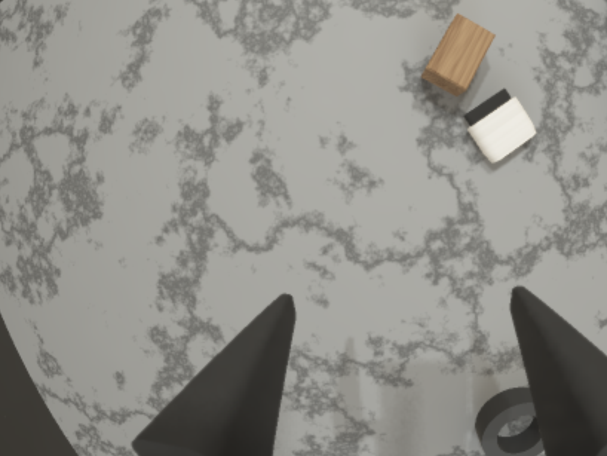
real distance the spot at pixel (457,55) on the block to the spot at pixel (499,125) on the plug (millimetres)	43
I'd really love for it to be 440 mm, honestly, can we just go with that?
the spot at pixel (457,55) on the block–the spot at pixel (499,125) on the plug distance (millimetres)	43
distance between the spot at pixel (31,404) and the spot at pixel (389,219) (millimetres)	2073
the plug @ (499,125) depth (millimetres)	191
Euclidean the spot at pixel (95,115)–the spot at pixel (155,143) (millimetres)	50
